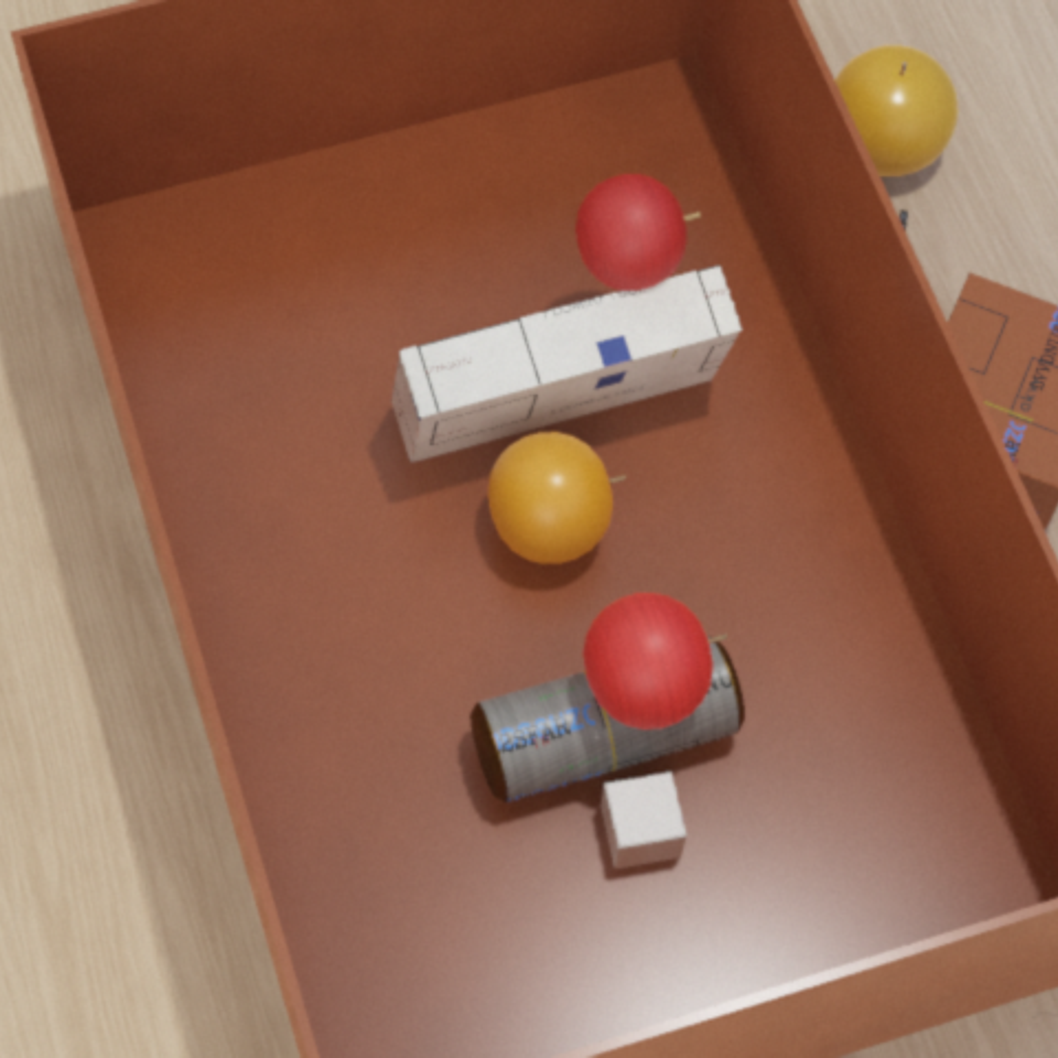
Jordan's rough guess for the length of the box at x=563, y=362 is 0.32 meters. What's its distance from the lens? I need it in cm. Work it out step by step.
Actual size ≈ 18.7 cm
Opposite edges: (396, 409), (734, 316)
Apparent size = √((734 − 396)² + (409 − 316)²) = 351 px
Focal length ≈ 2470 px
Distance from the camera = focal length × actual size / apparent size = 2470 × 18.7 / 351 = 131.6 cm
